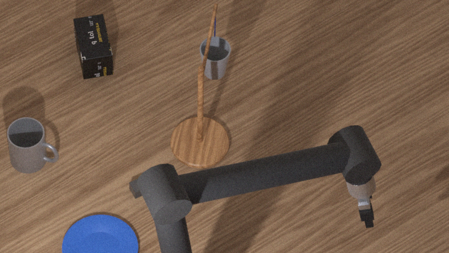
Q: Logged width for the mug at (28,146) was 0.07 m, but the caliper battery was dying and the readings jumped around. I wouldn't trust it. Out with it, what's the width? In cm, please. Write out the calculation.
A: Distance: about 471.7 cm
Opposite edges: (9, 154), (44, 136)
Apparent span = sqrt((44 - 9)^2 + (154 - 136)^2) = 39 px
Focal length: about 2140 px
Physical span = distance * apparent span / focal length = 471.7 * 39 / 2140 = 8.6 cm
